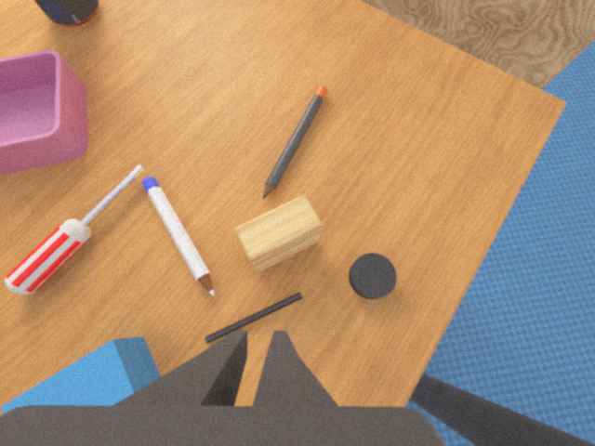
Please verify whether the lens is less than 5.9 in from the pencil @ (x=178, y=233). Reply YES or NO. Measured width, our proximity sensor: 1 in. NO
